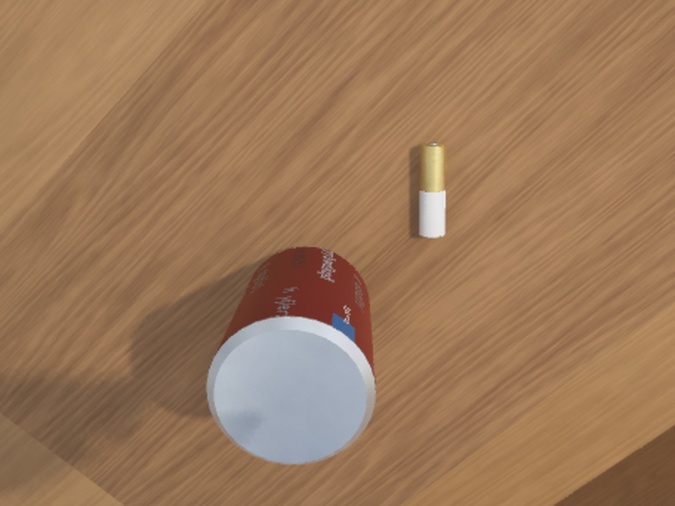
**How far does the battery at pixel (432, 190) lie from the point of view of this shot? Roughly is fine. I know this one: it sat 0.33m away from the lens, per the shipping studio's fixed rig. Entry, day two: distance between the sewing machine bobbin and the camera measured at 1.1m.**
0.33m.

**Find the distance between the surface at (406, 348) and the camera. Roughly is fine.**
0.37m.

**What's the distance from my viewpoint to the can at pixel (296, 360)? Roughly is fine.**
0.26m.

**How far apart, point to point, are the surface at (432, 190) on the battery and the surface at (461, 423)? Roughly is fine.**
0.16m.

